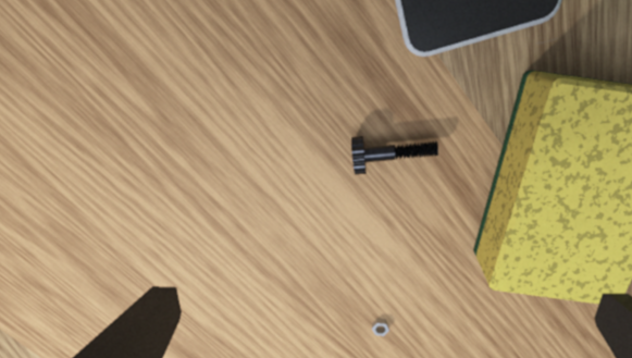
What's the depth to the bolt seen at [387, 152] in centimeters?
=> 20.1
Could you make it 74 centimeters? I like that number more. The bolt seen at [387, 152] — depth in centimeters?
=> 20.1
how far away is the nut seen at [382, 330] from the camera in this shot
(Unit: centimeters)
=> 25.2
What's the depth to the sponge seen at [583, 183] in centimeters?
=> 16.8
